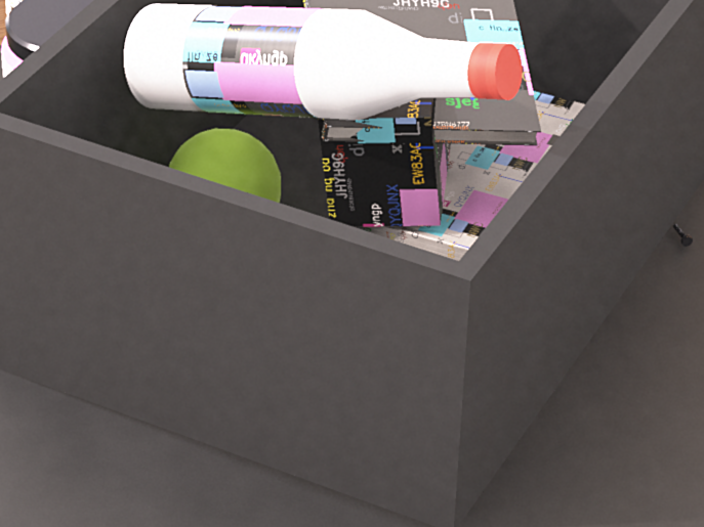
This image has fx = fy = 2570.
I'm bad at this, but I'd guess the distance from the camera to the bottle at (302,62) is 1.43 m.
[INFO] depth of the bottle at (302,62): 1.39 m.
